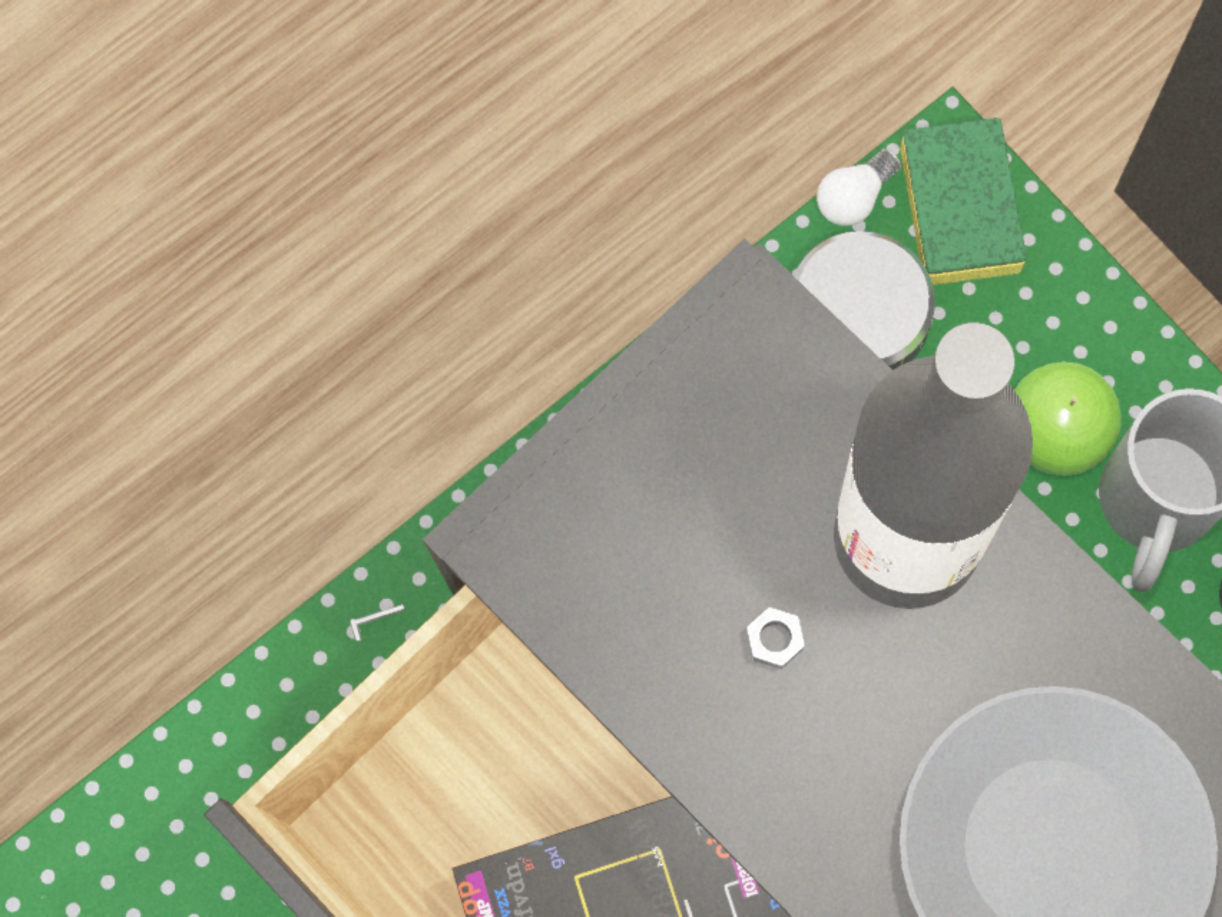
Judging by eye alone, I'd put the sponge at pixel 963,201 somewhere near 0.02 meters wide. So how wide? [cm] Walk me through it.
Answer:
Depth ≈ 134.5 cm
Edges: (912, 210), (1014, 192)
Size in the image = √((1014 - 912)² + (210 - 192)²) = 104 px
Focal length ≈ 2270 px
Physical size = depth · size in the image / focal length = 134.5 · 104 / 2270 = 6.2 cm
